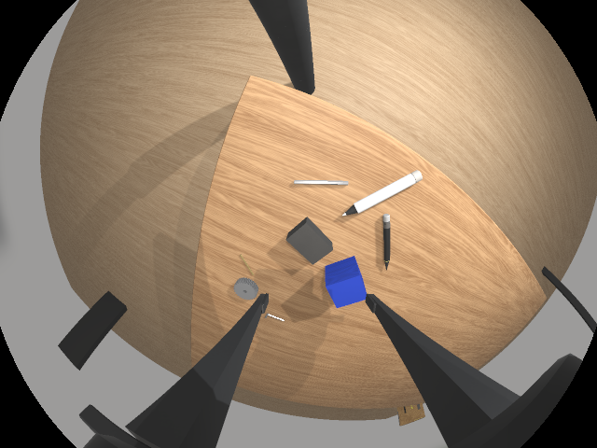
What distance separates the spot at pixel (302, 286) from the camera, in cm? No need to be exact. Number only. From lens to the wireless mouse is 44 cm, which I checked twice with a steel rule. 32
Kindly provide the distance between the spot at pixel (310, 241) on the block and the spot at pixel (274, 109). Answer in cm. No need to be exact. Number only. 18
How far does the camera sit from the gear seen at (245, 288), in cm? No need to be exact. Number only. 32
